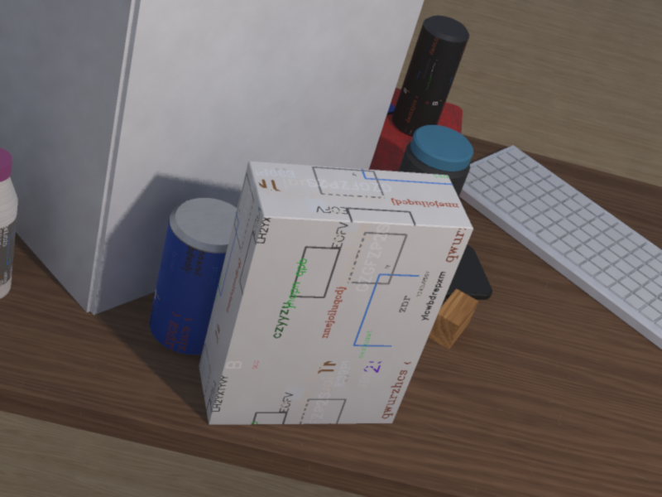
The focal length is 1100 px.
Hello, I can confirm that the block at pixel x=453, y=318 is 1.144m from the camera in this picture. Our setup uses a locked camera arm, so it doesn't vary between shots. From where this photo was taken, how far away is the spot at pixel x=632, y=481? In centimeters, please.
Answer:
107.5 centimeters.
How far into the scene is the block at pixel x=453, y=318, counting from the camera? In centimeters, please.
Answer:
114.4 centimeters.
